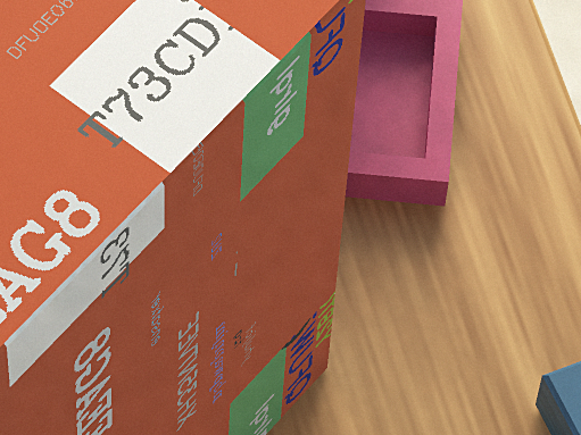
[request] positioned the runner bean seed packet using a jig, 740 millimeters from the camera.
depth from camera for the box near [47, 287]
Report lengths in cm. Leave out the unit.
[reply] 71.7
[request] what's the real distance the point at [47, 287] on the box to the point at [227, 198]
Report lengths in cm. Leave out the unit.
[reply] 7.1
